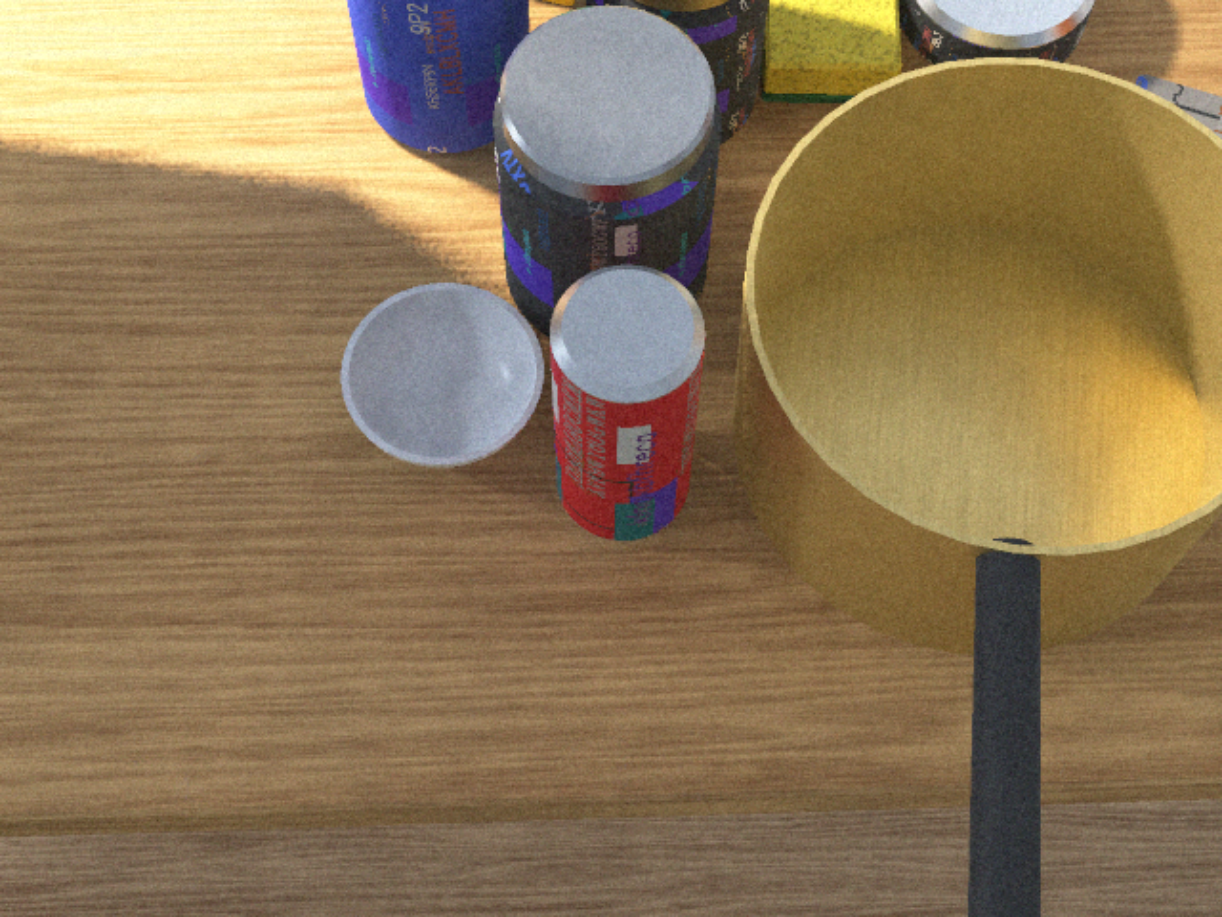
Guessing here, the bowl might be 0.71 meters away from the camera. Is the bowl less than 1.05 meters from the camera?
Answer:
Yes
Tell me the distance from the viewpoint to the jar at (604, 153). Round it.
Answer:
0.68 meters
